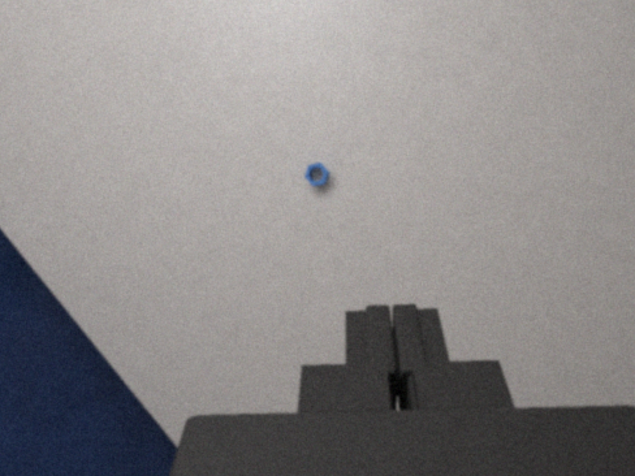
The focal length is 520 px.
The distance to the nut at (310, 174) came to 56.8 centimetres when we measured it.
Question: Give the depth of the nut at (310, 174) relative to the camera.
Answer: 56.8 centimetres

